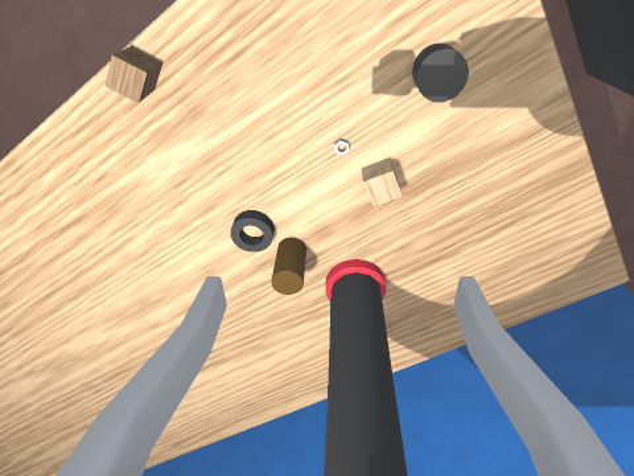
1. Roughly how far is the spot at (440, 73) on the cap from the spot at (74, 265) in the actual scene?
55.7 centimetres
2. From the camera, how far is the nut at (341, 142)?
45.6 centimetres
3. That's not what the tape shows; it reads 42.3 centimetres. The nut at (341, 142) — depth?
42.3 centimetres
